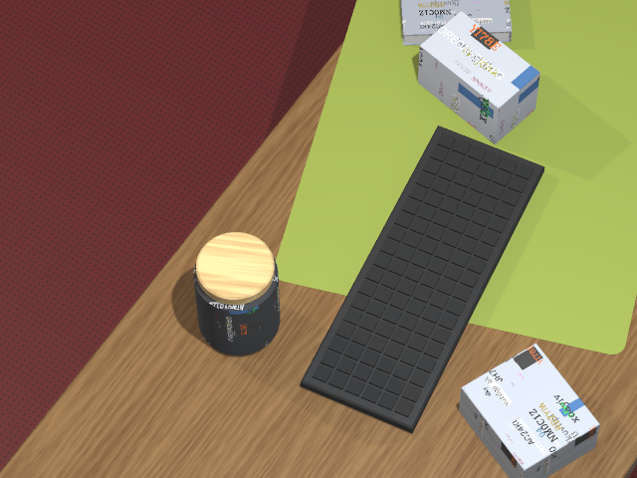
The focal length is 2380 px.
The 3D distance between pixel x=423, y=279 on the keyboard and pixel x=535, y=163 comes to 20 cm.
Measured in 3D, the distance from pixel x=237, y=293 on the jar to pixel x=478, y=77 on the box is 40 cm.
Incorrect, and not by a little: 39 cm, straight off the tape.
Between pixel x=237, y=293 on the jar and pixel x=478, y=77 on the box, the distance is 39 cm.
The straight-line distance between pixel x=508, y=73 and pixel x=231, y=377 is 45 cm.
